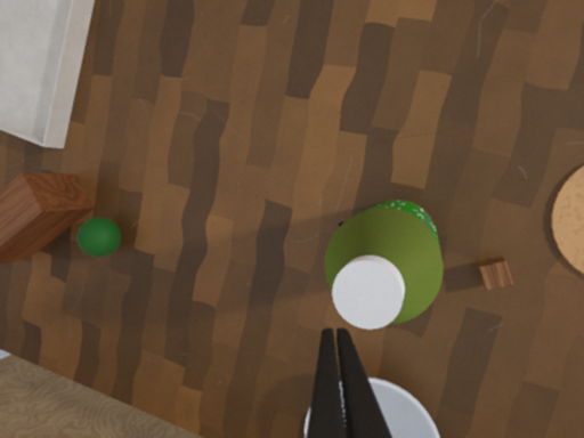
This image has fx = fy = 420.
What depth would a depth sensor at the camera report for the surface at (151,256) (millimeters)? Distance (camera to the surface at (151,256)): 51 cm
510mm
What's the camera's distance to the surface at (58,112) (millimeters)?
about 513mm
